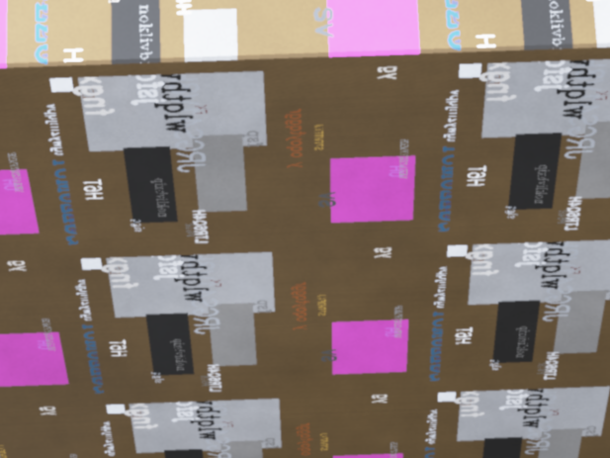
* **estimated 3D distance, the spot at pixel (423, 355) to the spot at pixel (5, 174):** 169 mm.
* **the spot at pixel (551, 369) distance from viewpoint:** 944 mm.
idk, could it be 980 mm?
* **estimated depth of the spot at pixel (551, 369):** 944 mm.
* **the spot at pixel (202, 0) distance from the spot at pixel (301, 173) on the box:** 69 mm.
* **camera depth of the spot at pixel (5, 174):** 819 mm.
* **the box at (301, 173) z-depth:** 824 mm.
